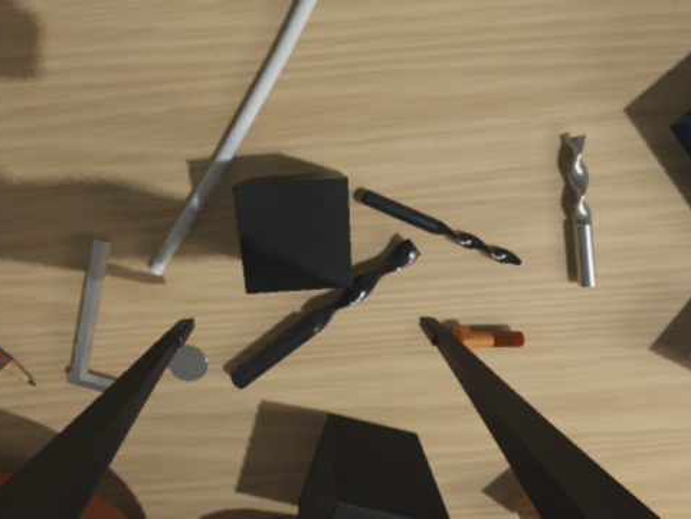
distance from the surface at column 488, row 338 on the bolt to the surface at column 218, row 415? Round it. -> About 0.15 metres.
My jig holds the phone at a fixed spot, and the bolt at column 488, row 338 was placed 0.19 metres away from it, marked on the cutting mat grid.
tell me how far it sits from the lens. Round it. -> 0.19 metres.
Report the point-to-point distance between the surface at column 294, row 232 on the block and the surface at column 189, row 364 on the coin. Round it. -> About 0.1 metres.
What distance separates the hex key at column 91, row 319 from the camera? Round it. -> About 0.17 metres.
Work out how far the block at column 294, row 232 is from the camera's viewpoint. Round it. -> About 0.13 metres.
